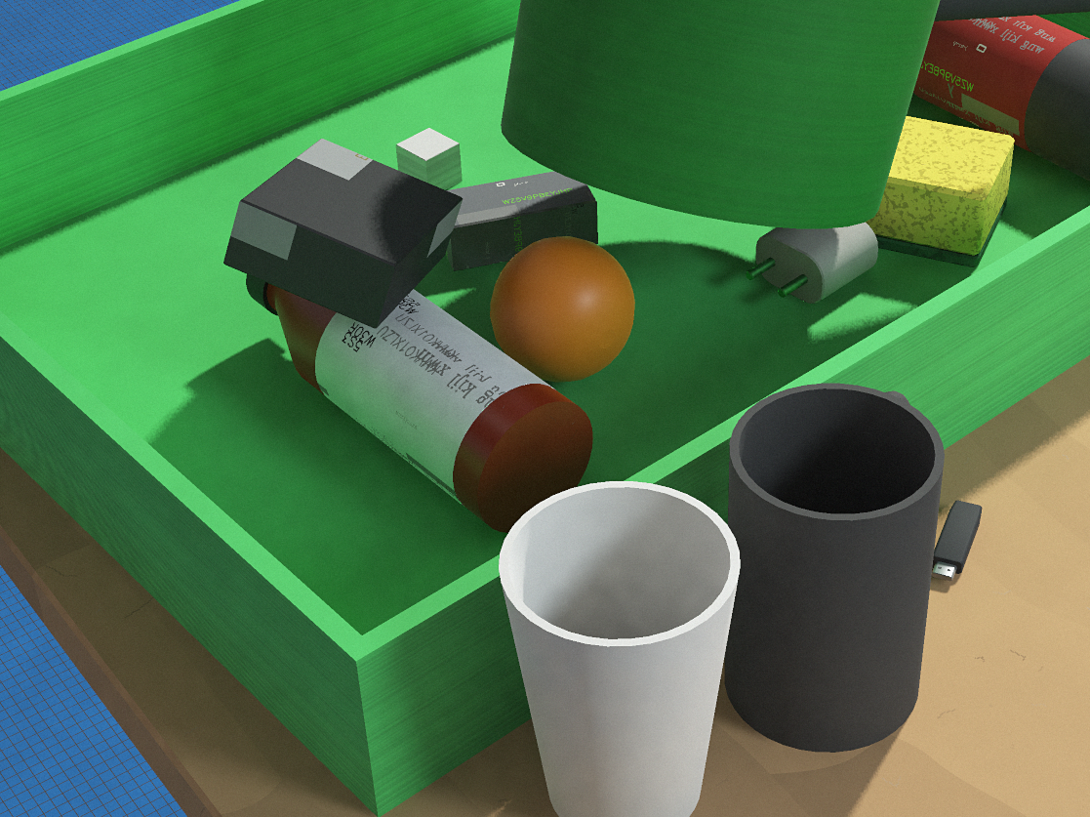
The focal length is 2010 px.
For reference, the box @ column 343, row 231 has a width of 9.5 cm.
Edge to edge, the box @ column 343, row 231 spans 9.5 cm.
